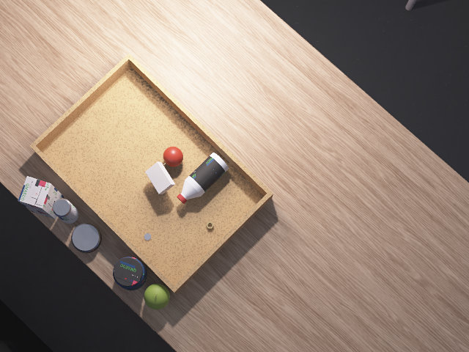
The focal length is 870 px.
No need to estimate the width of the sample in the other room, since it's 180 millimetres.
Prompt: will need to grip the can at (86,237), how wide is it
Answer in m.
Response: 0.09m.

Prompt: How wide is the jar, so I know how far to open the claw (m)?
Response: 0.1m.

